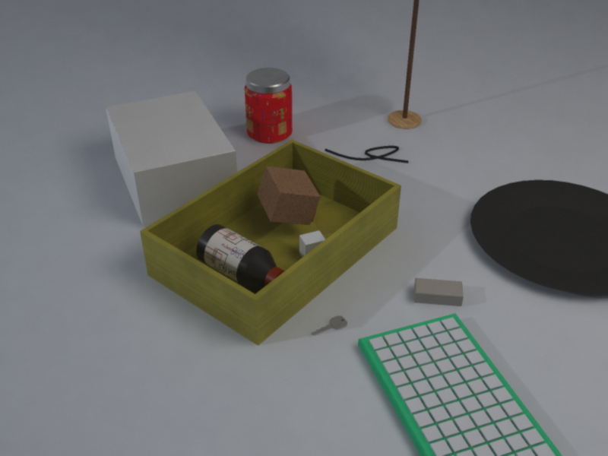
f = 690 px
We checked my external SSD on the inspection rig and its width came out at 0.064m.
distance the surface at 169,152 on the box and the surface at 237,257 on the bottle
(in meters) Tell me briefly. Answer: Looks like 0.218m.
